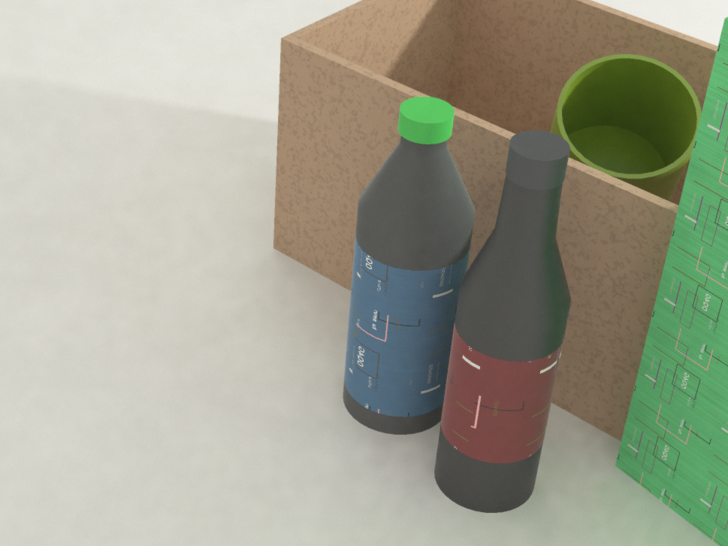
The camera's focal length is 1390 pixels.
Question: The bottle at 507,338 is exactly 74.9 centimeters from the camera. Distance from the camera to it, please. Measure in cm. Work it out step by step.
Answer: Depth = 74.9 cm (from the question)
So the depth is 74.9 cm.
